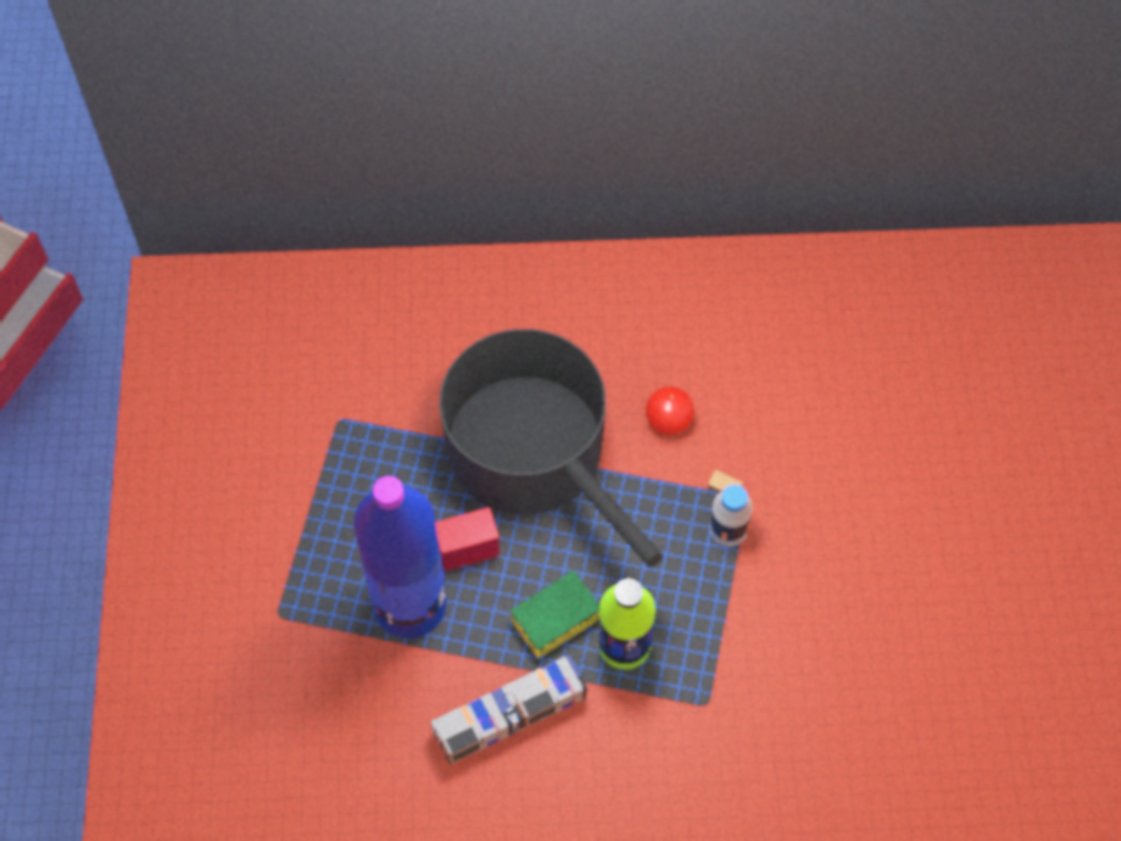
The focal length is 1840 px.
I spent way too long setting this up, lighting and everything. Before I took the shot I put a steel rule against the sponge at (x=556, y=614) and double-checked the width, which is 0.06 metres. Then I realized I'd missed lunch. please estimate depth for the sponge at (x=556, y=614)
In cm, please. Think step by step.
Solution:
Physical size ≈ 6.0 cm (as stated)
Endpoints: (541, 590), (571, 637)
Size in pixels = √((571 - 541)² + (637 - 590)²) = 56 px
Distance from the camera = focal length · physical size / size in pixels = 1840 · 6.0 / 56 = 197.1 cm
